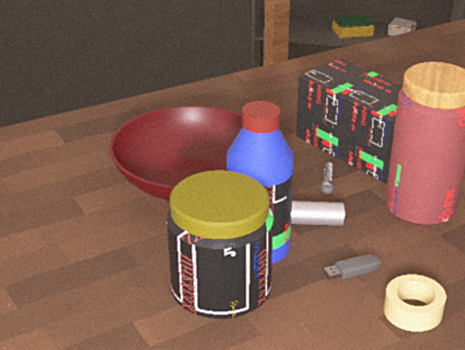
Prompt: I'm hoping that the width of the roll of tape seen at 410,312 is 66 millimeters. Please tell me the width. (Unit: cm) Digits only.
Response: 4.7

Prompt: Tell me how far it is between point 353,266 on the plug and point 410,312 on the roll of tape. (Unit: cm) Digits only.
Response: 7.9

